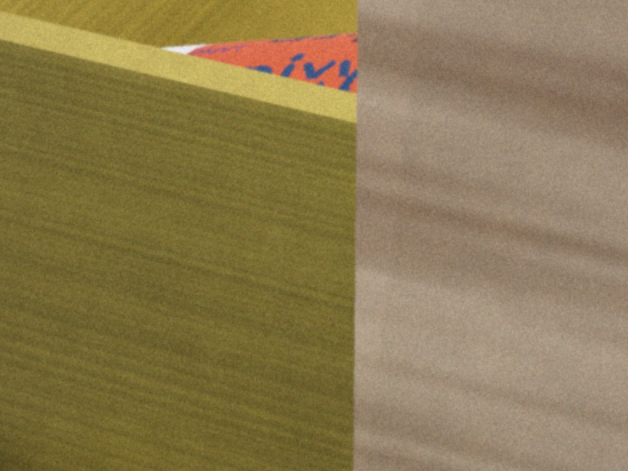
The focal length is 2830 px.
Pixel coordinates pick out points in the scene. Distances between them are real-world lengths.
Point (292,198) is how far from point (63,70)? Roughly 0.044 m.
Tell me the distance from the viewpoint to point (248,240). Roughly 0.465 m.
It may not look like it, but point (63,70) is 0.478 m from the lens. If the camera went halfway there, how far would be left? 0.239 m.
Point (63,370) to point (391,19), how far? Roughly 0.247 m.
